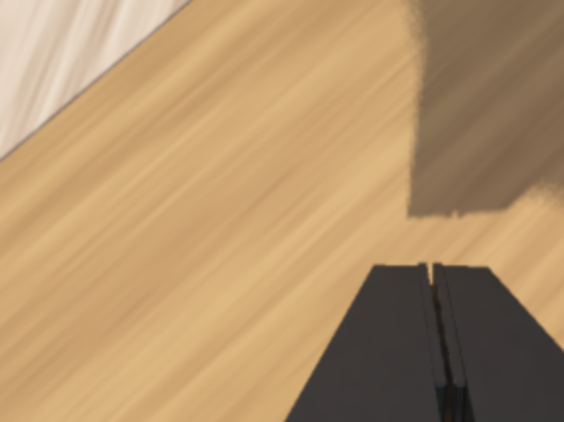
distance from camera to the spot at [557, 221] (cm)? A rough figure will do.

Around 15cm.

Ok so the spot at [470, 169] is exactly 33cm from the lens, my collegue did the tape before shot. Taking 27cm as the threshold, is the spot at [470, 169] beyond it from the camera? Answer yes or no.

Yes.

